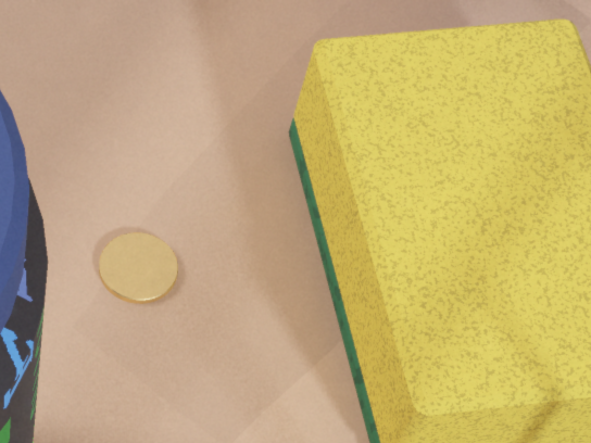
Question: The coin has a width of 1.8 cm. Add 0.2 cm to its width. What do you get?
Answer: 2 cm

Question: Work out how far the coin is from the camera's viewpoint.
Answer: 36.4 cm

